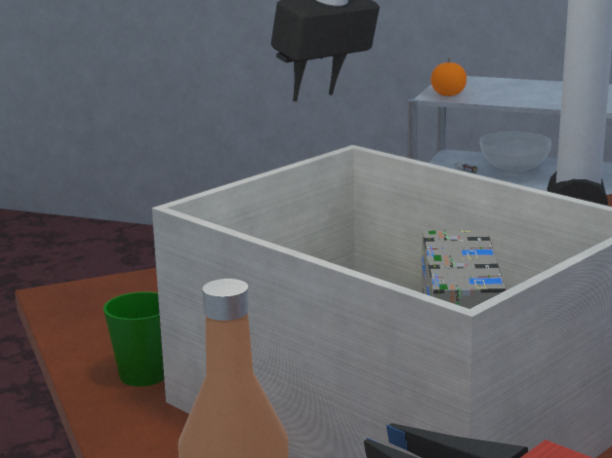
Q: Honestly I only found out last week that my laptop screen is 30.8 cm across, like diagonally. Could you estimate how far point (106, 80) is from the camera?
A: 401.1 cm.
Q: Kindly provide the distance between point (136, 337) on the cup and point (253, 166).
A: 268.5 cm.
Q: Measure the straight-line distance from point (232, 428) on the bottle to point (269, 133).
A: 311.7 cm.
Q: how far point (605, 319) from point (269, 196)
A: 39.7 cm.
